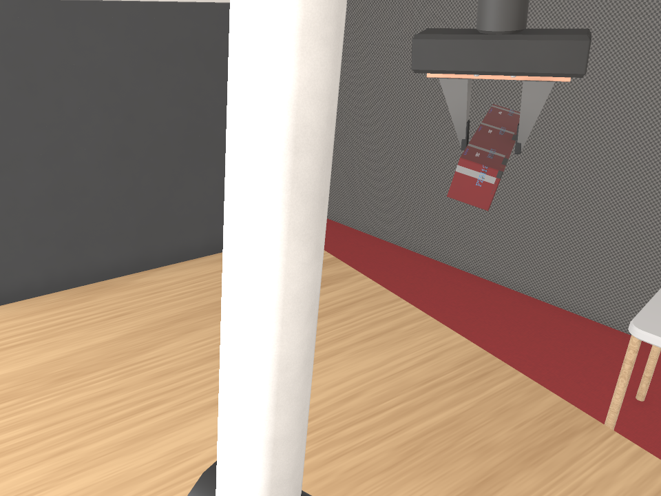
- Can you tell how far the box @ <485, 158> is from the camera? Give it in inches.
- 20.8 inches.
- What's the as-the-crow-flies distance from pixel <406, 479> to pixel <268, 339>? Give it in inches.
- 12.2 inches.
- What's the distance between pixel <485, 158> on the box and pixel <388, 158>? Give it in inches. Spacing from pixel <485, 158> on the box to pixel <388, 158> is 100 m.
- 100 m can't be right. It looks like about 99.9 inches.
